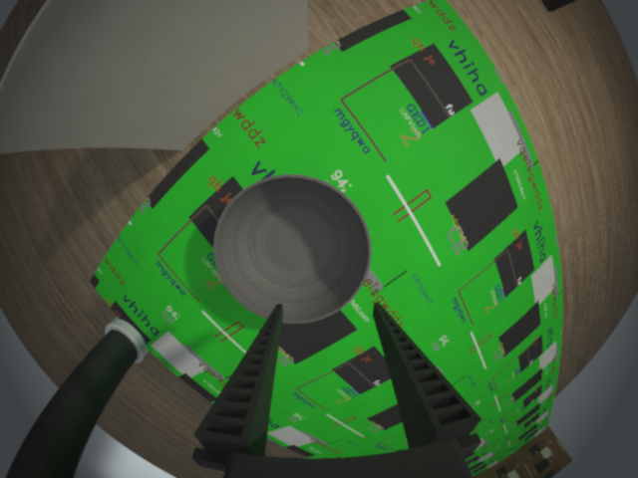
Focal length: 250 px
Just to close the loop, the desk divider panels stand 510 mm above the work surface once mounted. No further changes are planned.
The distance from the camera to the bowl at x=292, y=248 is 291 mm.
